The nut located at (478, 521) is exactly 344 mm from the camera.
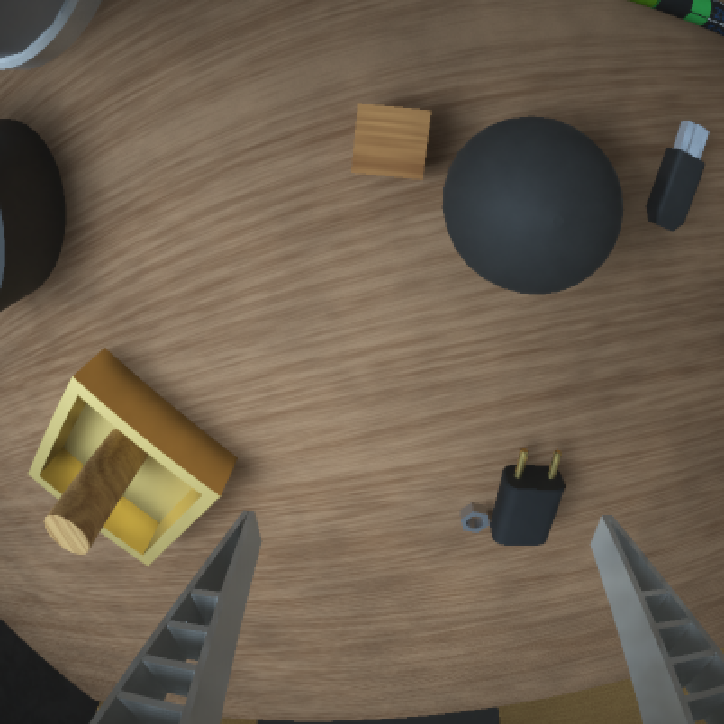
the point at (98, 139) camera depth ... 245 mm
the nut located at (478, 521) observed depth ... 344 mm
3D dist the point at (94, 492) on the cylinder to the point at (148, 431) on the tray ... 56 mm
